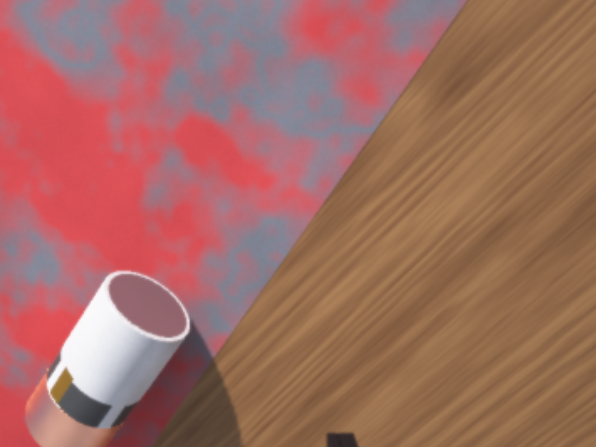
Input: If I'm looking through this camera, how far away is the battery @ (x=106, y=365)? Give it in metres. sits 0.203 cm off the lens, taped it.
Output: 0.203 cm can't be right. It looks like about 0.203 metres.
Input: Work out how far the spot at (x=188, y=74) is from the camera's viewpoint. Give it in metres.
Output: 0.206 metres
